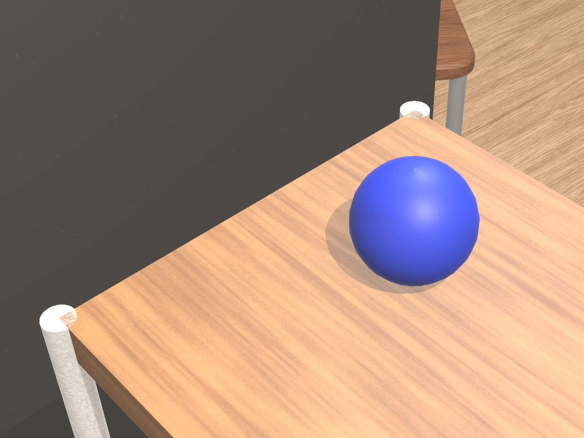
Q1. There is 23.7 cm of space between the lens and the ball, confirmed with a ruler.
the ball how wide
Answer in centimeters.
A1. ~3.2 cm

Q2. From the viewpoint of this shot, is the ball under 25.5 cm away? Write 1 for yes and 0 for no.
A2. 1

